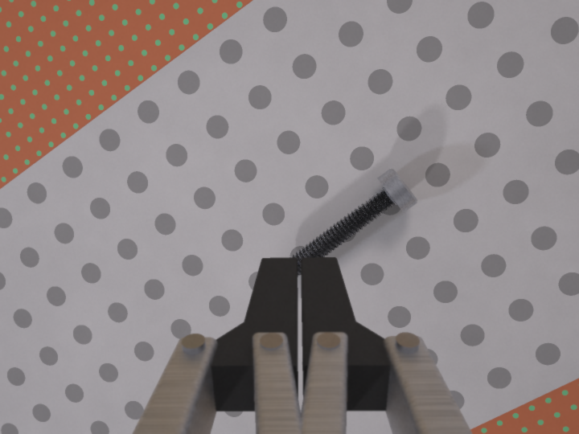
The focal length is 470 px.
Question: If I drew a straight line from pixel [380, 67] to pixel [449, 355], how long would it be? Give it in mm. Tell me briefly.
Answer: In the real scene, pixel [380, 67] and pixel [449, 355] are separated by 137 millimetres, point to point.

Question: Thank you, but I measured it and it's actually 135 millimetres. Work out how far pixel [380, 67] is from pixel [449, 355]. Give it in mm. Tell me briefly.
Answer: The segment joining pixel [380, 67] and pixel [449, 355] has a length of 135 millimetres.

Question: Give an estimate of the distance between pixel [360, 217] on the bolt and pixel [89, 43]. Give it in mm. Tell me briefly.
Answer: A straight line from pixel [360, 217] on the bolt to pixel [89, 43] would be 149 millimetres long.

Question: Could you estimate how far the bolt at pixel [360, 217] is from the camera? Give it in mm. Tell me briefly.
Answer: The bolt at pixel [360, 217] sits 202 millimetres from the camera.

